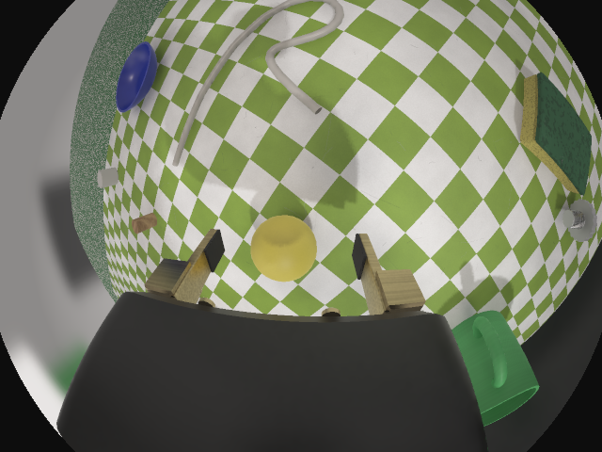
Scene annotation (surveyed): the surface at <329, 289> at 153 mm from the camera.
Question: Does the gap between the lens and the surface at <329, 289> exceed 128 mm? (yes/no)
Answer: yes

